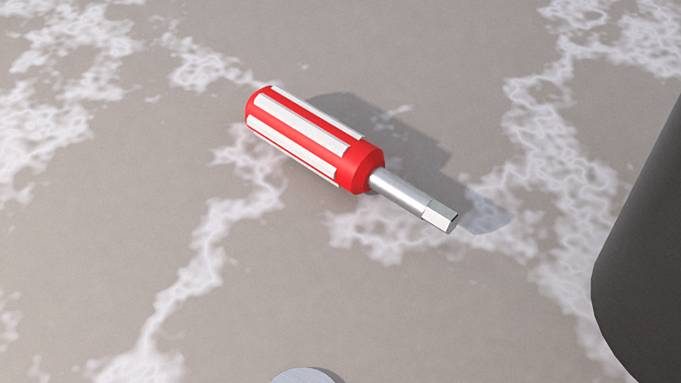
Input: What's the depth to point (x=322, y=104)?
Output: roughly 27.4 cm
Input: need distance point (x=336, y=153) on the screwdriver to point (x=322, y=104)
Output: roughly 4.8 cm
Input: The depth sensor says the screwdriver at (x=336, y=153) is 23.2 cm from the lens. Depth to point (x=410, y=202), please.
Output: roughly 22.5 cm
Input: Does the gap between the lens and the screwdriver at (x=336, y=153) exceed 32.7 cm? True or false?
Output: false
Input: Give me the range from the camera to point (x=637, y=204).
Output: roughly 18.3 cm
